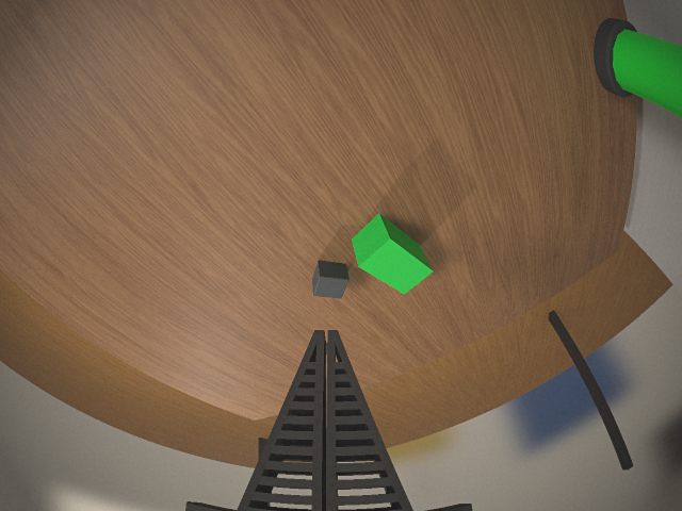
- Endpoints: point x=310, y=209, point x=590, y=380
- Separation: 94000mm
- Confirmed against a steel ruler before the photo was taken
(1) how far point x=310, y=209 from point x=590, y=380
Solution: It looks closer to 2160mm, so I'd double-check that 94000mm.
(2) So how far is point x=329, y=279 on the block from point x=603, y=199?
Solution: Approx. 397mm
